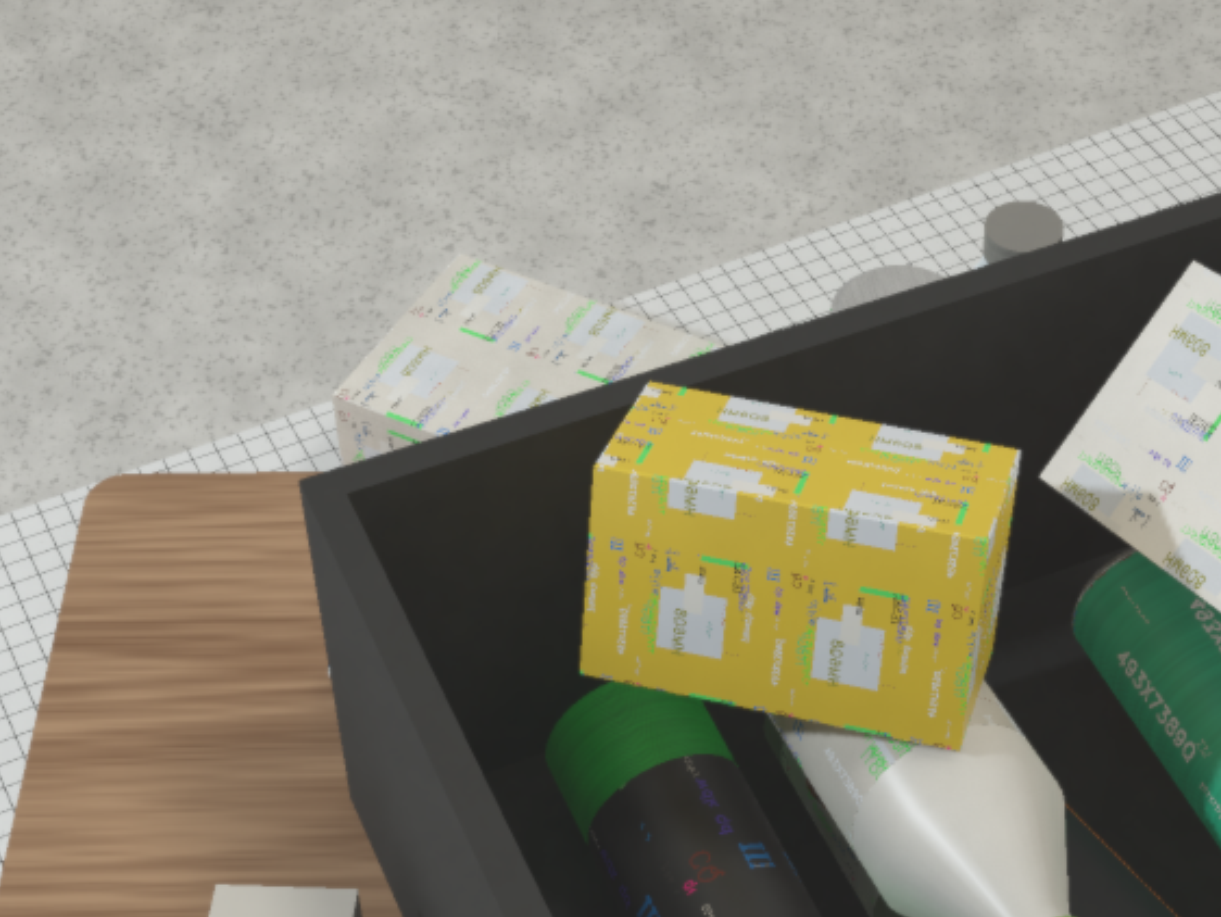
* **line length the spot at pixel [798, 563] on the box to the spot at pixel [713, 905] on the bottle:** 13.7cm
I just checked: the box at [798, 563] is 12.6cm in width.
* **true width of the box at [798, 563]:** 12.6cm
